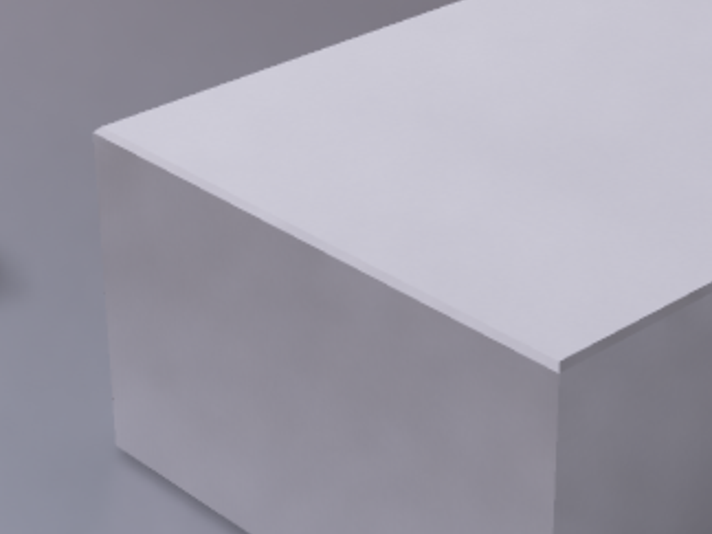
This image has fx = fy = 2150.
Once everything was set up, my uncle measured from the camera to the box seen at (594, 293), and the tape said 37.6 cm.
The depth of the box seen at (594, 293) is 37.6 cm.
